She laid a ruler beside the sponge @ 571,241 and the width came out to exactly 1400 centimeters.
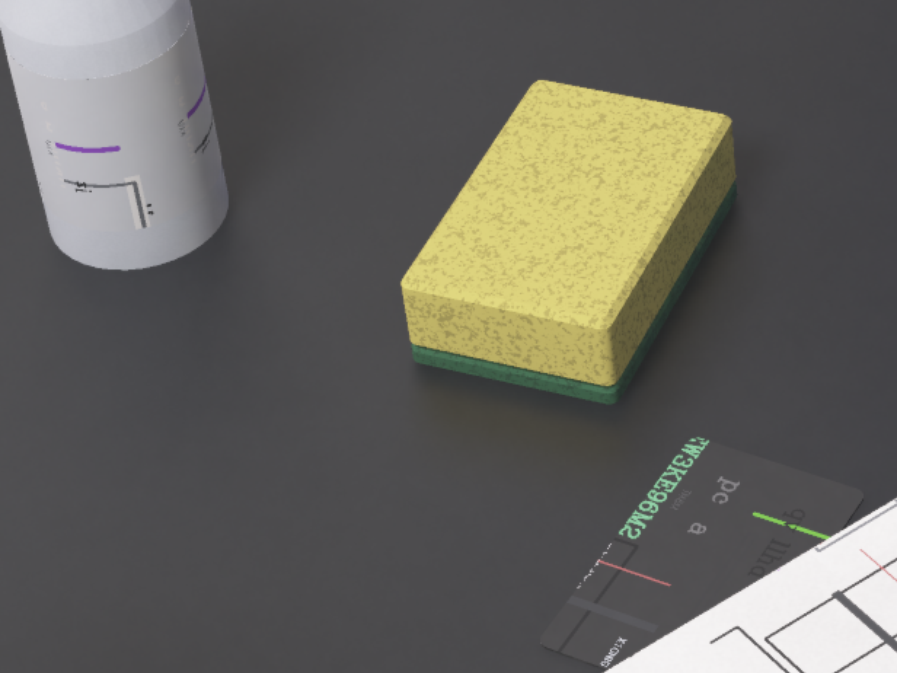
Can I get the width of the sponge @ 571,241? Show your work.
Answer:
1400 centimeters can't be right, so I'll go by the picture.
Depth ≈ 101.3 cm
Edge pixels: (469, 180), (676, 299)
Apparent span = √((676 − 469)² + (299 − 180)²) = 239 px
Focal length ≈ 3530 px
Actual span = depth × apparent span / focal length = 101.3 × 239 / 3530 = 6.9 cm
